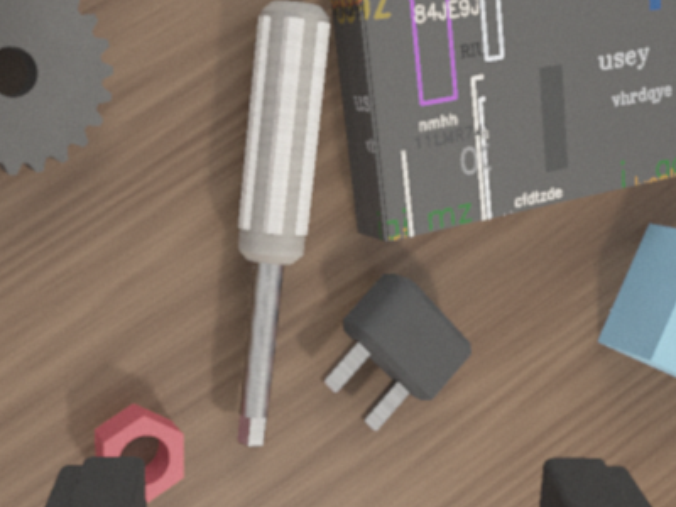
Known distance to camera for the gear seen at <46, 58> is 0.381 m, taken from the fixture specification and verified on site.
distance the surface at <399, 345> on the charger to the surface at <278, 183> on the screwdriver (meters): 0.098
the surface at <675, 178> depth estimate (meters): 0.556
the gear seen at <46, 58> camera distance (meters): 0.381
